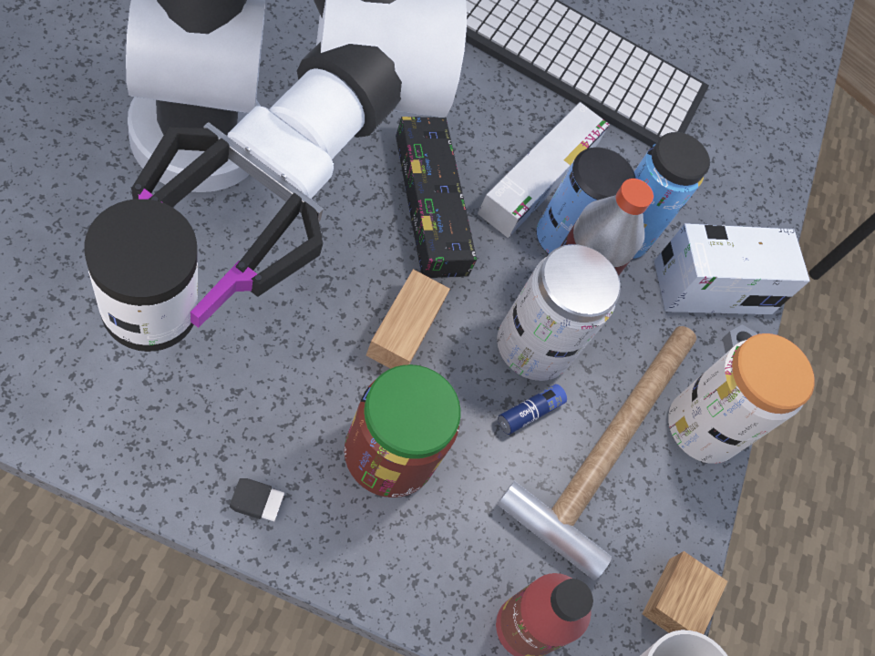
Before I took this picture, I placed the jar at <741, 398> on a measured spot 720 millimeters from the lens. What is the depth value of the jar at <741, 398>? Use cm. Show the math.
Depth ≈ 72.0 cm (your figure)
No estimate is needed, so the answer is 72.0 cm.
